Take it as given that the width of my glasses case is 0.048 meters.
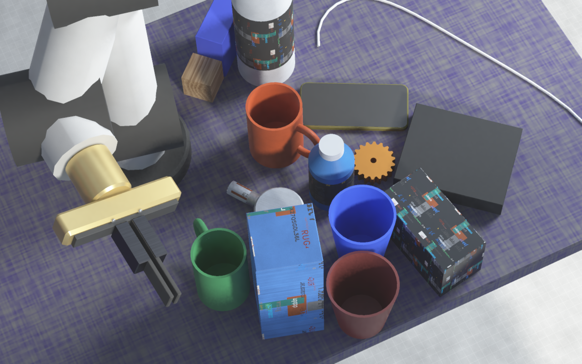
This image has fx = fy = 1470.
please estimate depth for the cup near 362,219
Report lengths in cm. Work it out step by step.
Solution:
True size ≈ 7.8 cm
Edges: (330, 222), (395, 219)
Apparent size = √((395 − 330)² + (222 − 219)²) = 65 px
Distance = focal length × true size / apparent size = 1470 × 7.8 / 65 = 176.4 cm
